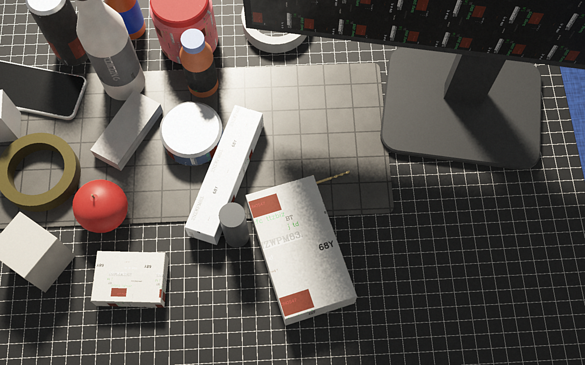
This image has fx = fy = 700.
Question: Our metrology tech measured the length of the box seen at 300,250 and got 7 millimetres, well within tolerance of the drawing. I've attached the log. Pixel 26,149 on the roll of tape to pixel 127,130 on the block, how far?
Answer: approx. 140 millimetres

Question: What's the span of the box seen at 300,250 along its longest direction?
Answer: It looks closer to 172 millimetres, so I'd double-check that 7 millimetres.

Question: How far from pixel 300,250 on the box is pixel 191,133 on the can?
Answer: approx. 221 millimetres

